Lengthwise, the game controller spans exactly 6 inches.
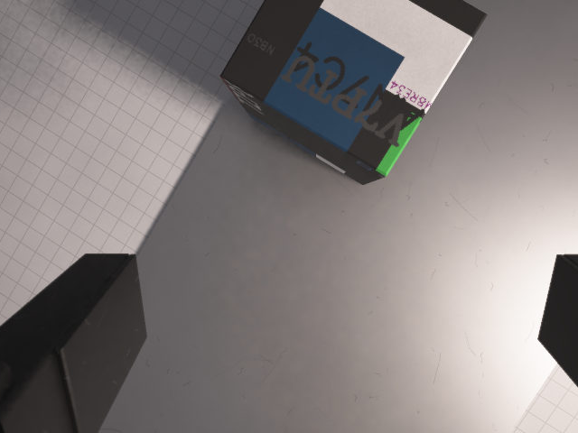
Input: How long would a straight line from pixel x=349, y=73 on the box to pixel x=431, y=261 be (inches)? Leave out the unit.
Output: 4.7
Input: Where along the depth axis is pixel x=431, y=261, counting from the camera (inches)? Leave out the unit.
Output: 9.3
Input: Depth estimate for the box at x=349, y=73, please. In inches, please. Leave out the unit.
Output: 6.2
